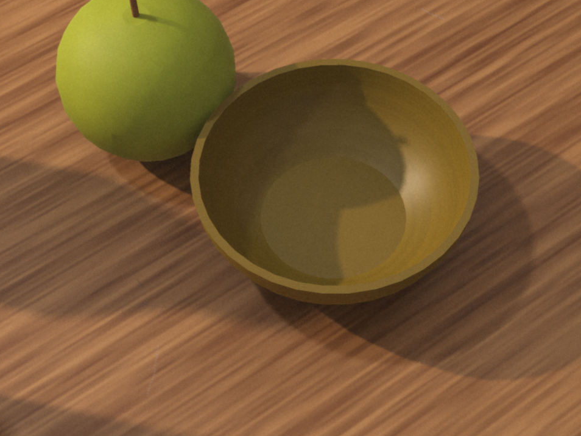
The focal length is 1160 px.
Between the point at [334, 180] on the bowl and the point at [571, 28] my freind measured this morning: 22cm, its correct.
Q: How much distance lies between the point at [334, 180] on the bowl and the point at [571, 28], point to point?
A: 22cm, as you mentioned.
